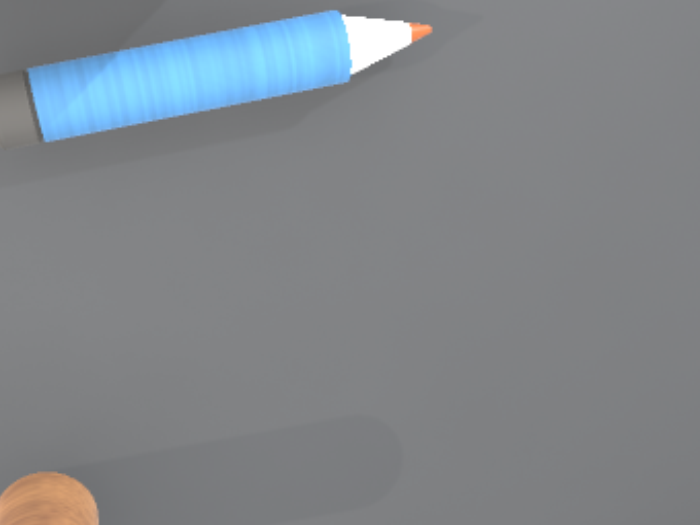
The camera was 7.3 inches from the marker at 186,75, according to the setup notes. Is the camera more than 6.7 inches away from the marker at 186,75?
yes
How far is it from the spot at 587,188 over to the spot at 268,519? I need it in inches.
It comes to 3.9 inches.
